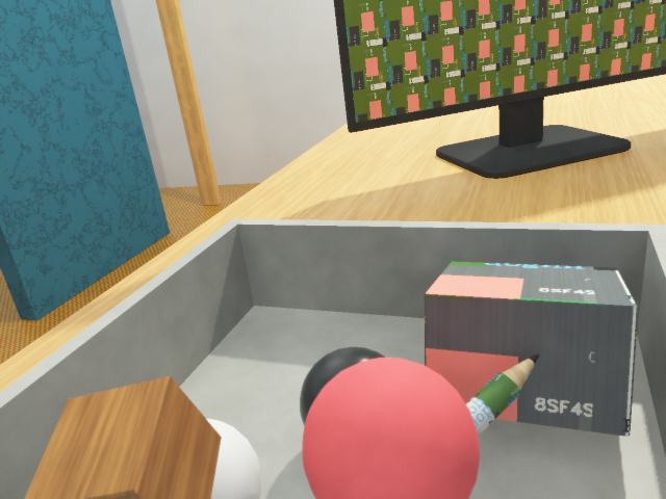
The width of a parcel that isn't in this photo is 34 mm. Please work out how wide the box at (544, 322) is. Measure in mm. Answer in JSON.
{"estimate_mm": 94}
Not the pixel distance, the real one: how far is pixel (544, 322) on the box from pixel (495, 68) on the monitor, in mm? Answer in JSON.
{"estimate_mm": 546}
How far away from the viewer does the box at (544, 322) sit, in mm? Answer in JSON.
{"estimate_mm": 260}
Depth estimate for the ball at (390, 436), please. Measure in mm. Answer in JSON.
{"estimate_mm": 184}
